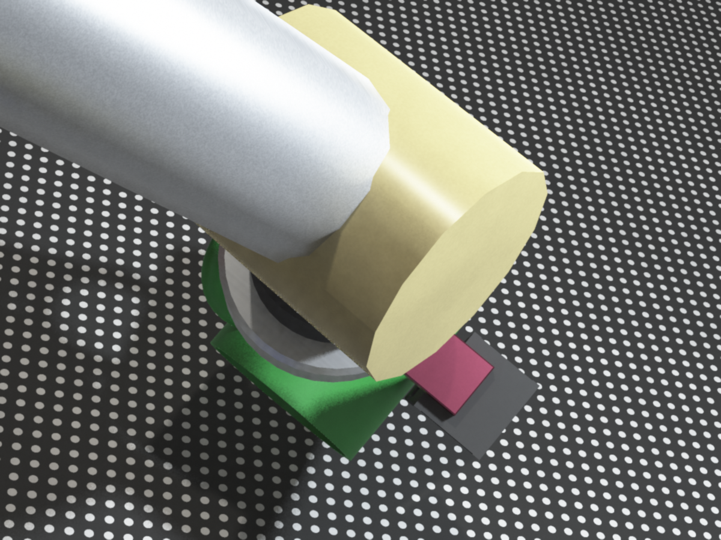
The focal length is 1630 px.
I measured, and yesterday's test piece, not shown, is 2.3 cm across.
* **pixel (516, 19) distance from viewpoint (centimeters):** 107.8
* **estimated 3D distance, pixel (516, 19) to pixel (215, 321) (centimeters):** 38.2
